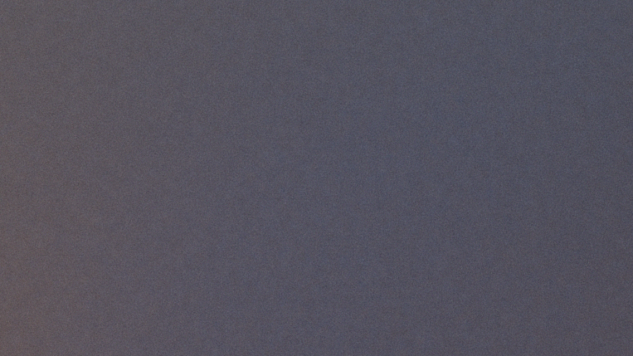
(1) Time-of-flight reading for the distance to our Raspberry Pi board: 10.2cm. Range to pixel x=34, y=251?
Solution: Approx. 60cm
